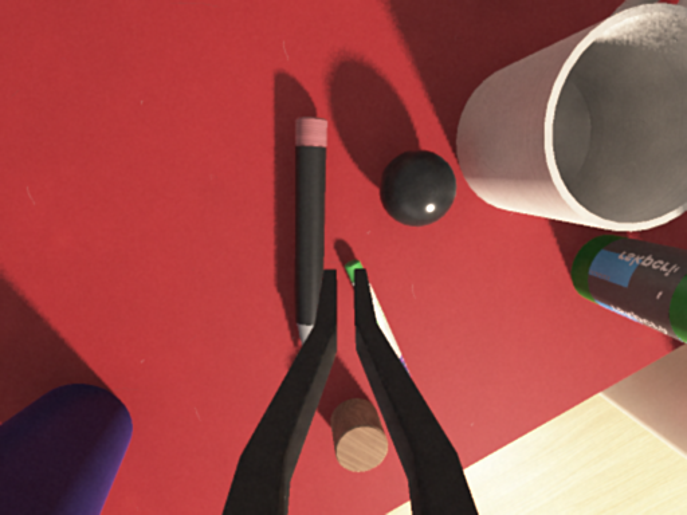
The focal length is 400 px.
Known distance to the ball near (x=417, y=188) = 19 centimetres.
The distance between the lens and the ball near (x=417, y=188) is 19 centimetres.
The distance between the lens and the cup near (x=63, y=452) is 18 centimetres.
